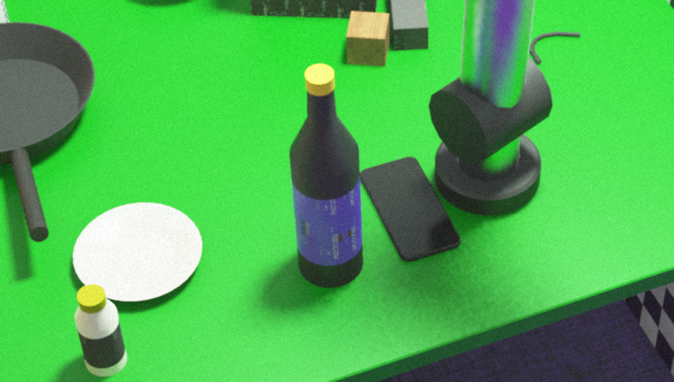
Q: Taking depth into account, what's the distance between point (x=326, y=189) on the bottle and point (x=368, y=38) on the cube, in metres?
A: 0.39
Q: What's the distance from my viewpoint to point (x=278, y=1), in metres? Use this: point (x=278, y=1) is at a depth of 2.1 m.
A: 2.1
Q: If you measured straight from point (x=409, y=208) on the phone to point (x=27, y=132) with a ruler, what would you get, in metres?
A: 0.49
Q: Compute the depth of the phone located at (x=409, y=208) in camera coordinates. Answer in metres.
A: 1.87
